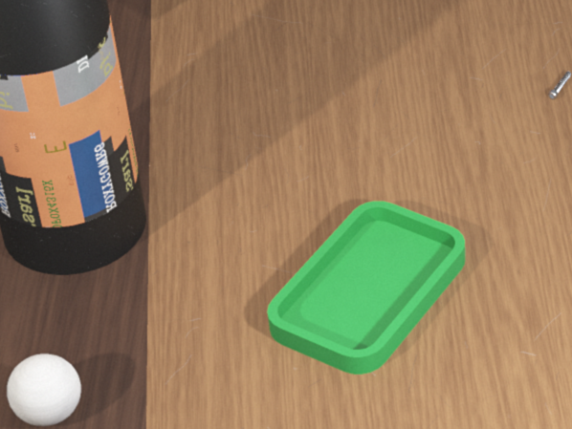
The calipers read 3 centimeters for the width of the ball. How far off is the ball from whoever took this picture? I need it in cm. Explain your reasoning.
Real span = 3.0 cm (as stated)
Edge pixels: (11, 373), (75, 405)
Span in the image = sqrt((75 - 11)^2 + (405 - 373)^2) = 72 px
Focal length ≈ 1930 px
Distance = focal length * real span / span in the image = 1930 * 3.0 / 72 = 80.4 cm
